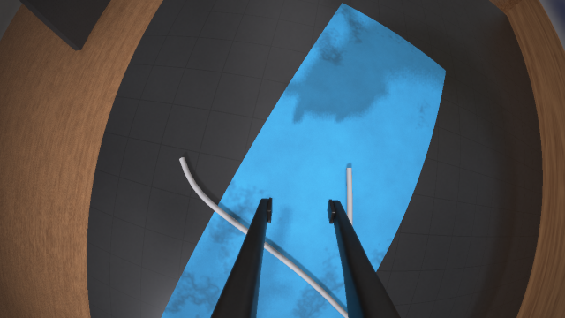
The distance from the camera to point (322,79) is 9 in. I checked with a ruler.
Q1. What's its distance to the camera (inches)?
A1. 9

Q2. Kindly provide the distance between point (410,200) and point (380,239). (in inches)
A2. 2

